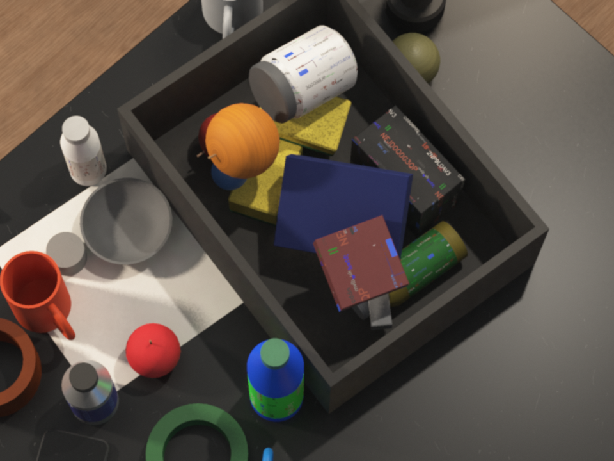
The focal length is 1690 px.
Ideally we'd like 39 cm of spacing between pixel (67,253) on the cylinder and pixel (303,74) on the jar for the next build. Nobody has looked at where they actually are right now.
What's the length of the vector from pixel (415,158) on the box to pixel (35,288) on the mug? About 46 cm
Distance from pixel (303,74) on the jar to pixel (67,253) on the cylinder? About 34 cm
